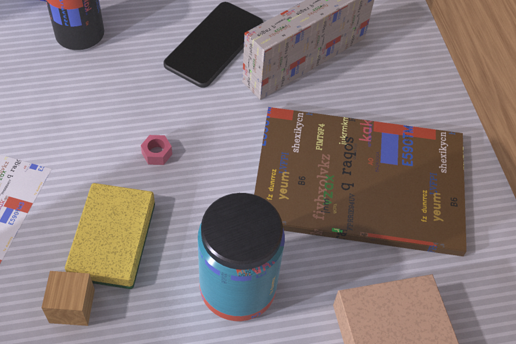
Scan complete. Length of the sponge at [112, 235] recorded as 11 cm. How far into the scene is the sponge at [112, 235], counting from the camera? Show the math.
Physical span ≈ 11.0 cm (from the question)
Edge pixels: (97, 283), (122, 187)
Span in the image = √((122 - 97)² + (283 - 187)²) = 99 px
Focal length ≈ 720 px
Distance from the camera = focal length · physical span / span in the image = 720 · 11.0 / 99 = 80.0 cm
